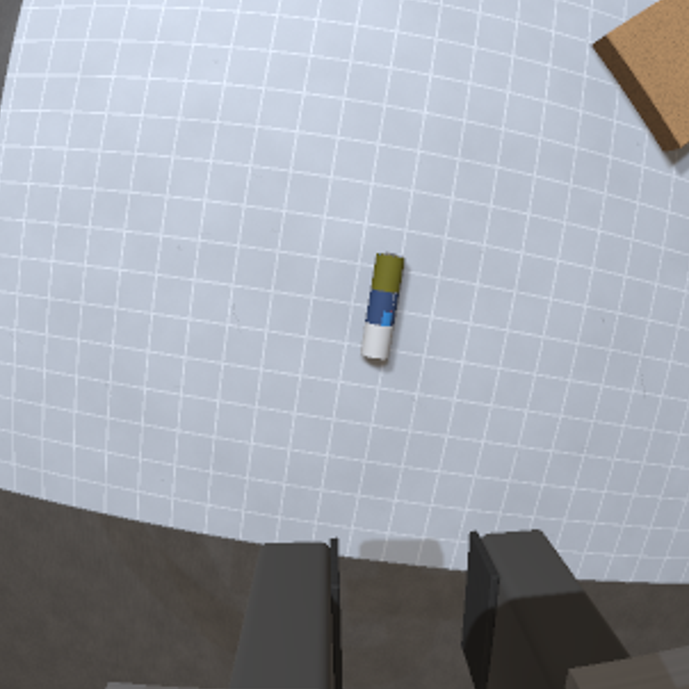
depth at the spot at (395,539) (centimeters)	42
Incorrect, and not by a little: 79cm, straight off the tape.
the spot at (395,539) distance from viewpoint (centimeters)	79
